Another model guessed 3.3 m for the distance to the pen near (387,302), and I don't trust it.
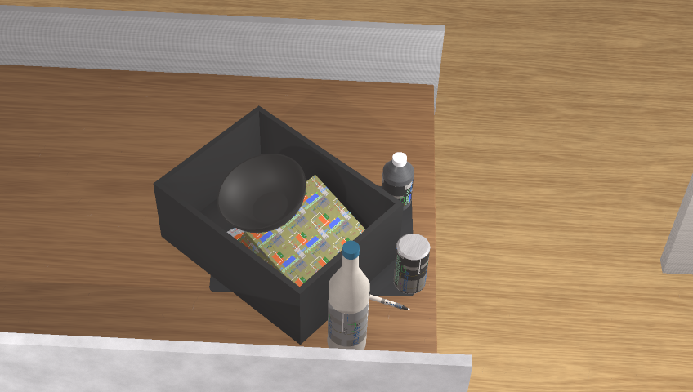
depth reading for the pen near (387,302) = 2.33 m.
